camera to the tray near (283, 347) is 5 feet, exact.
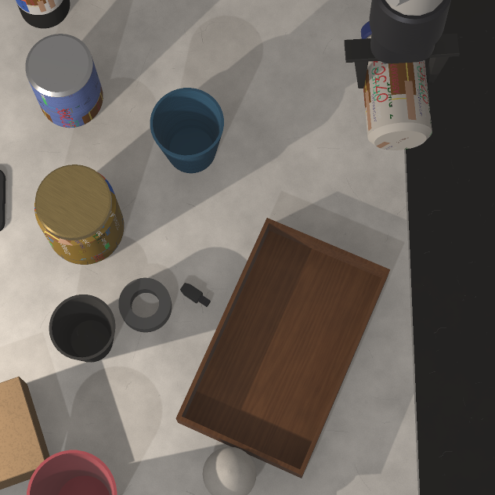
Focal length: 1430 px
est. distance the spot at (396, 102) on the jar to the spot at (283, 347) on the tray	1 foot
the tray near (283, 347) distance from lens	5 feet
